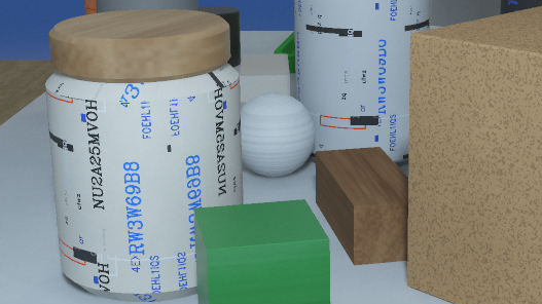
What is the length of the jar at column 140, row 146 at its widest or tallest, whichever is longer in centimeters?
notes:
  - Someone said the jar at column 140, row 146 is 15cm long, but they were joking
10.8 cm

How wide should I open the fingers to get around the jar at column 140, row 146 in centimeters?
6.7 cm

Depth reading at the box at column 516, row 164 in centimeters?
34.4 cm

